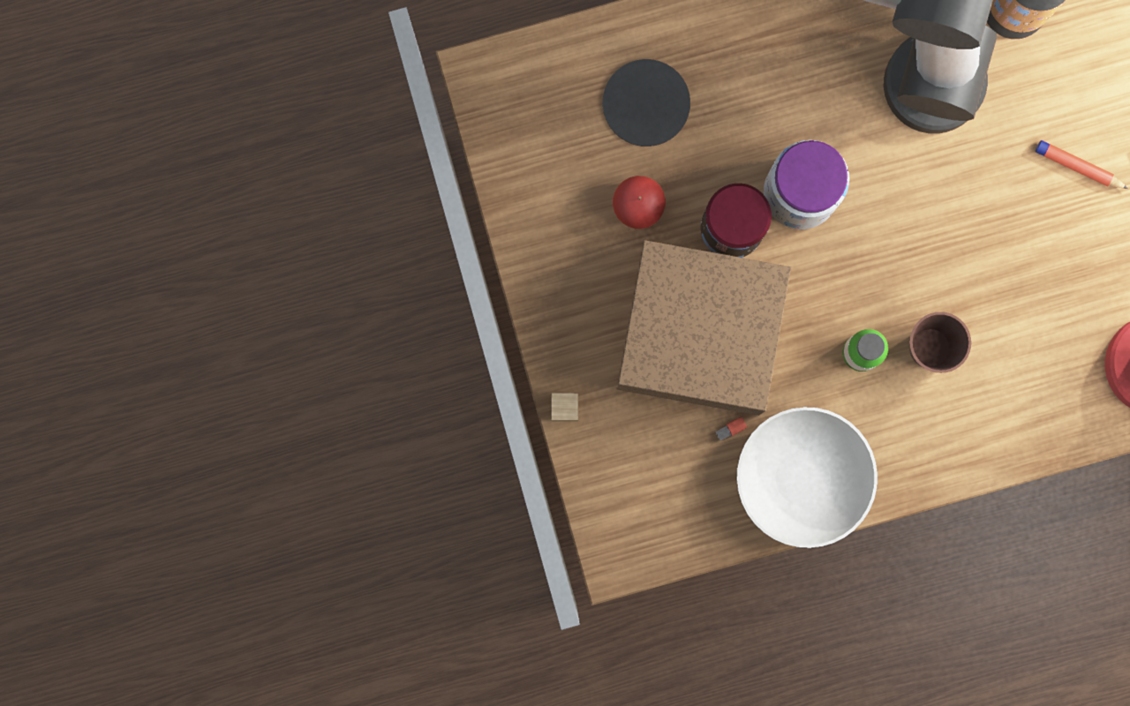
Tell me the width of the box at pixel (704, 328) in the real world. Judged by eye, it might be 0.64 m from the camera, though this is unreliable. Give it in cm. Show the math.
Depth ~ 267.2 cm
Edge pixels: (630, 315), (776, 341)
Size in the image = sqrt((776 - 630)**2 + (341 - 315)**2) = 148 px
Focal length ~ 2390 px
Physical size = depth * size in the image / focal length = 267.2 * 148 / 2390 = 16.5 cm
